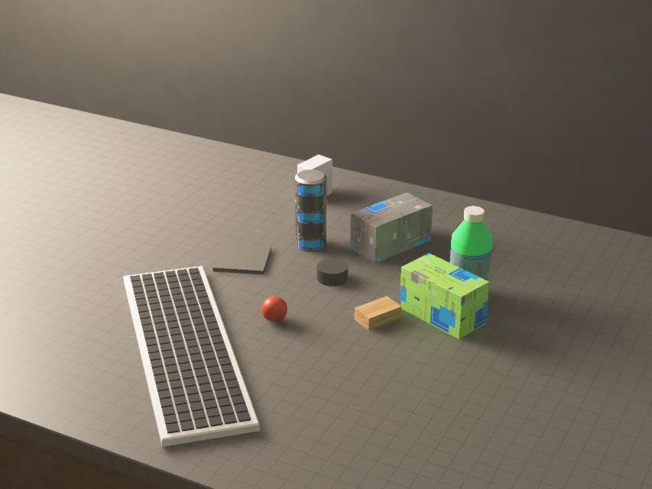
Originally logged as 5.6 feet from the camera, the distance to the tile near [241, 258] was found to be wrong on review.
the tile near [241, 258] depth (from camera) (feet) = 6.3
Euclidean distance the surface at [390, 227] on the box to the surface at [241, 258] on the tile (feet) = 0.8
